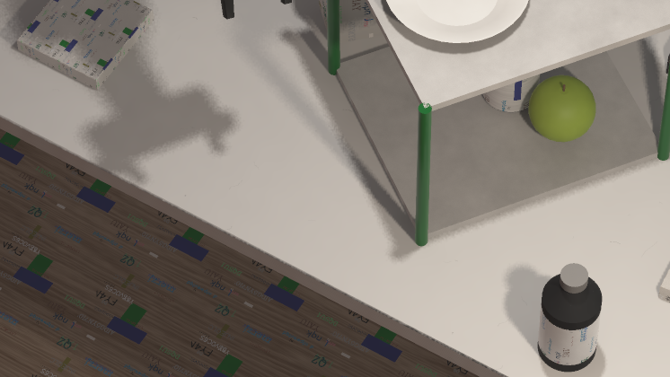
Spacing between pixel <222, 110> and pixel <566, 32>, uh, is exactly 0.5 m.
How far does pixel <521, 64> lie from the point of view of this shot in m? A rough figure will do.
3.5 m.
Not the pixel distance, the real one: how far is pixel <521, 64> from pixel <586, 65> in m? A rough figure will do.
0.3 m.
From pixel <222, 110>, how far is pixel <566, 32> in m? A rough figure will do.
0.5 m.
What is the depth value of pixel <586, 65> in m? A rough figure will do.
3.8 m.
